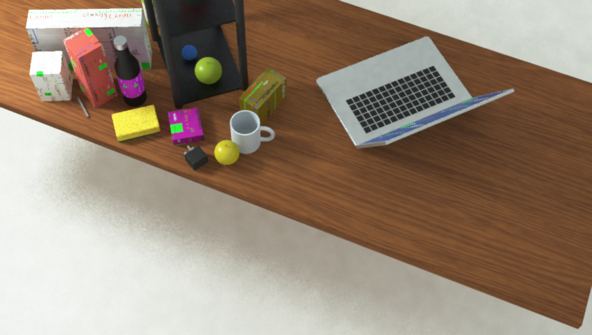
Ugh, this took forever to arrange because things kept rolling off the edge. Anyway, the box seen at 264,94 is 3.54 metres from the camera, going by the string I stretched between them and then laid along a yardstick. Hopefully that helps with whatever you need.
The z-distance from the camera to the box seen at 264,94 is 3.54 metres.
